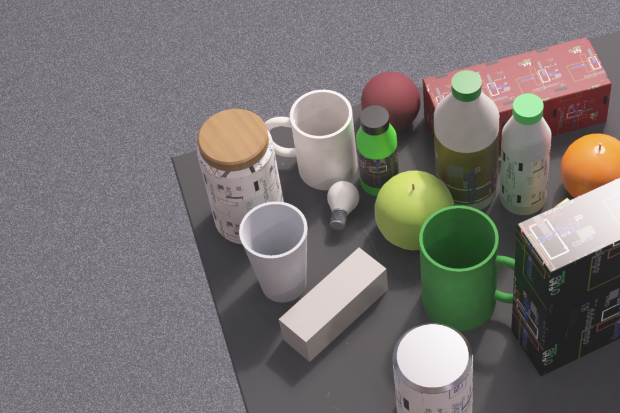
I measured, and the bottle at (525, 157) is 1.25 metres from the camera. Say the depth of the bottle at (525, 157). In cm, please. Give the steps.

Depth: about 125.0 cm, as given
So the depth is 125.0 cm.
